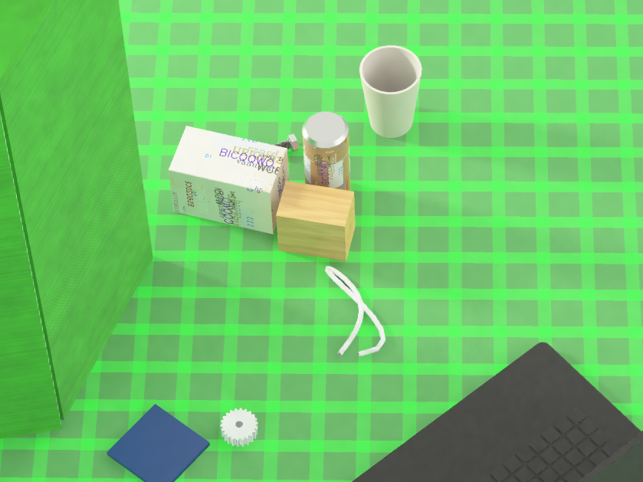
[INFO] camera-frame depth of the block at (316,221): 326 cm.
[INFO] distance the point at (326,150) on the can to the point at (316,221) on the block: 8 cm.
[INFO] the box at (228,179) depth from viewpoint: 328 cm.
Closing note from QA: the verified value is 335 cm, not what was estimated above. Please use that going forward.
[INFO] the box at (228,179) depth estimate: 335 cm.
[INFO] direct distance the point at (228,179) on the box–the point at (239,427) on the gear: 30 cm.
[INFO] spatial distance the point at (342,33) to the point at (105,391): 59 cm.
